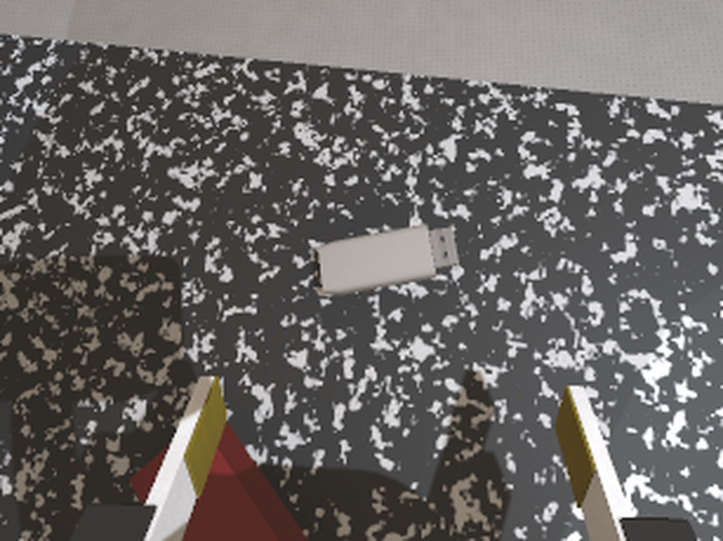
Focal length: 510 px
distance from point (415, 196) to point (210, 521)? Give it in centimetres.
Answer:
Roughly 13 cm.
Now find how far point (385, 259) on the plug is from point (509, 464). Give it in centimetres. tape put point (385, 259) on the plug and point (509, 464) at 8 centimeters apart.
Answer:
Straight line: 8 cm.
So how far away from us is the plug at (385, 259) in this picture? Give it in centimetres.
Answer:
That's 18.5 cm.
